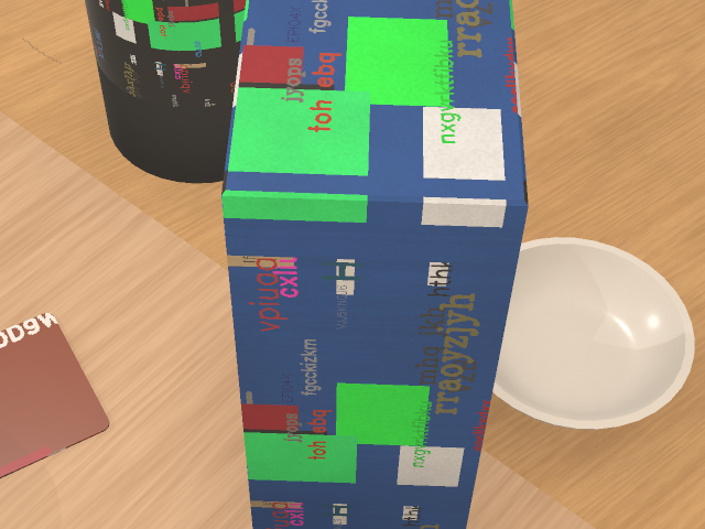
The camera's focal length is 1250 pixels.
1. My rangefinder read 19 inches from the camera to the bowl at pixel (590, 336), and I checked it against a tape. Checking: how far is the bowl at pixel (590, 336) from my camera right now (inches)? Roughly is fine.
19 inches
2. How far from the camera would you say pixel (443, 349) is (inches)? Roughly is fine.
12 inches
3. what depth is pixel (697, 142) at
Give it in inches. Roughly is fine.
22 inches
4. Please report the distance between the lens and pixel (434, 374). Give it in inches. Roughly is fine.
13 inches
